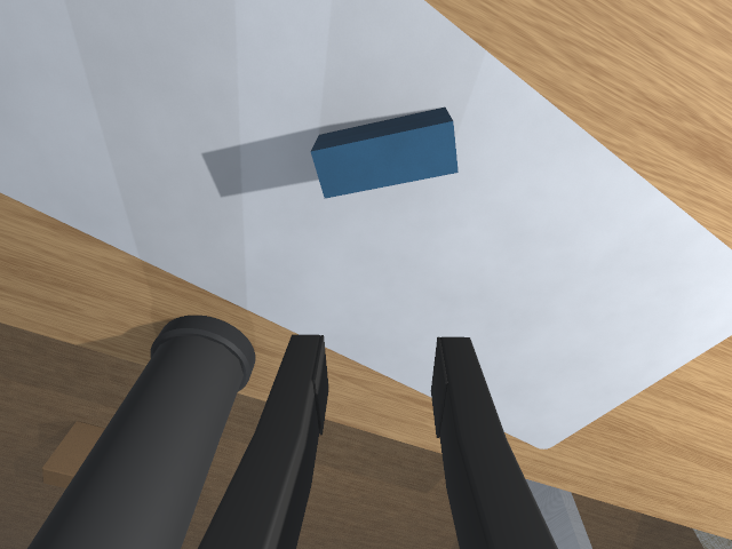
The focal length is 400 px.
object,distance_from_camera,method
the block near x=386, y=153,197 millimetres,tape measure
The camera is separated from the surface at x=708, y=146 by 219 millimetres.
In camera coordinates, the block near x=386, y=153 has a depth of 197 millimetres.
